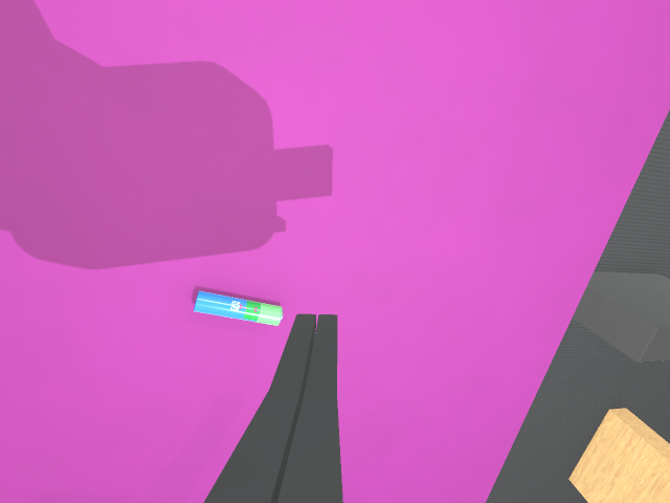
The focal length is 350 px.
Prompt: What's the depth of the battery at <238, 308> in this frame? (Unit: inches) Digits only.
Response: 7

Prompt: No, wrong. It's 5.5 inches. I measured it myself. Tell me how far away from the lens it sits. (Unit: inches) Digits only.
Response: 5.5

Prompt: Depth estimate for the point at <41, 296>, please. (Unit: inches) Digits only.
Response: 5.1

